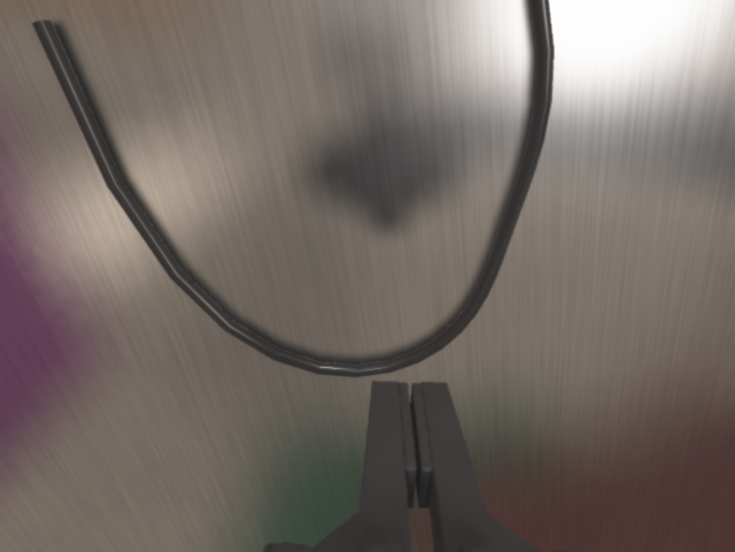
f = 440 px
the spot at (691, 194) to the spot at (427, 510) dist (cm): 19.1
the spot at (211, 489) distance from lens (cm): 23.1
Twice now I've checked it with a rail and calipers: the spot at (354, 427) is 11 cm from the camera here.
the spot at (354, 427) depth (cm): 11
